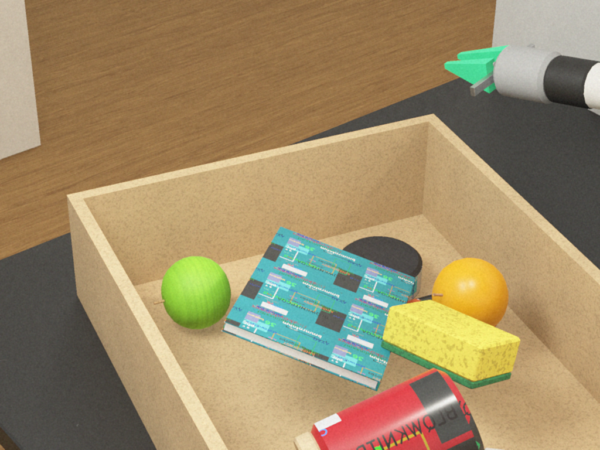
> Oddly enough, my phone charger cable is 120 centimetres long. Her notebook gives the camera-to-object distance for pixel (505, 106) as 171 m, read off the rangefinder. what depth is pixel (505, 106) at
171 m can't be right. It looks like about 171 centimetres.
